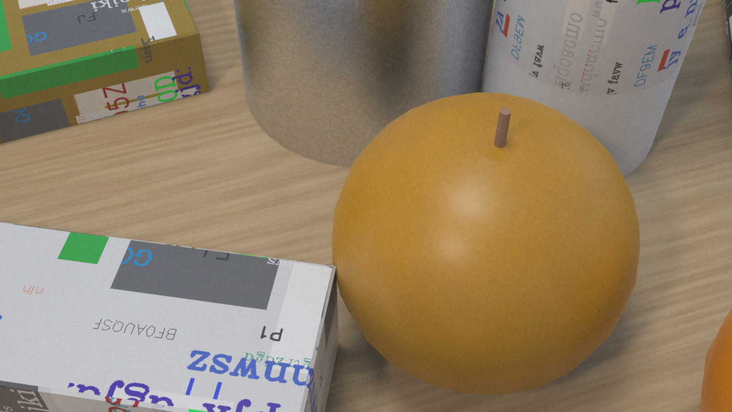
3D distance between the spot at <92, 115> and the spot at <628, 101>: 17.7 centimeters
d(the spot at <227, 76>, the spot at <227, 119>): 2.3 centimeters
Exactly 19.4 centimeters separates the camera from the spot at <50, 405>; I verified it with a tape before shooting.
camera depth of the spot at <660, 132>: 29.7 centimeters
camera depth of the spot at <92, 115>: 29.6 centimeters
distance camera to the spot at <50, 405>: 19.4 centimeters
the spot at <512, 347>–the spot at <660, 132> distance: 14.1 centimeters
